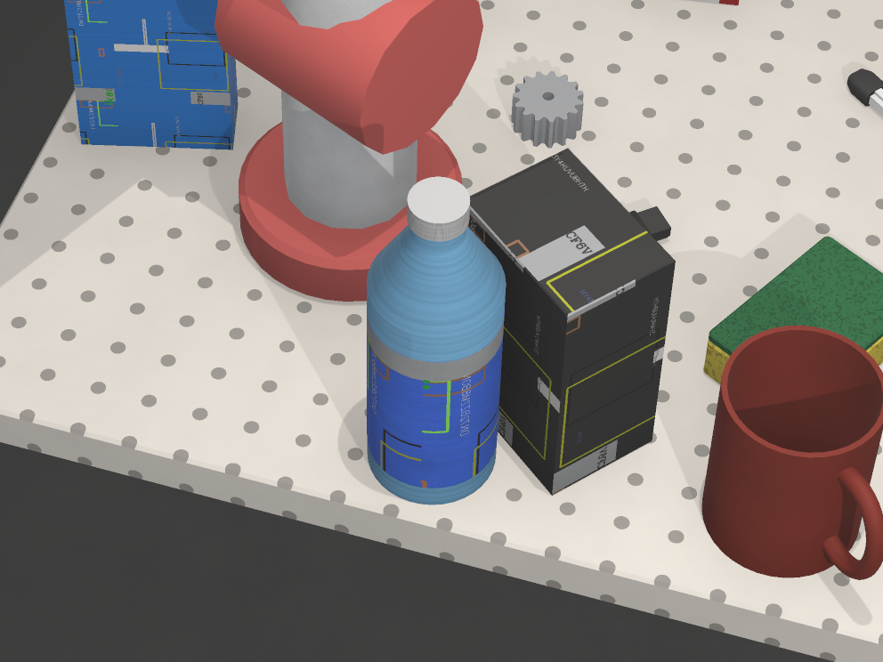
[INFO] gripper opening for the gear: 0.04 meters
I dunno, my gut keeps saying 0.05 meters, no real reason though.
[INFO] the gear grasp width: 0.04 meters
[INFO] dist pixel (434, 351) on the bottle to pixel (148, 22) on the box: 0.3 meters
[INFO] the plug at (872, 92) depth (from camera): 1.6 meters
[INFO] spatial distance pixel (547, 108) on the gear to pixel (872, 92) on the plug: 0.2 meters
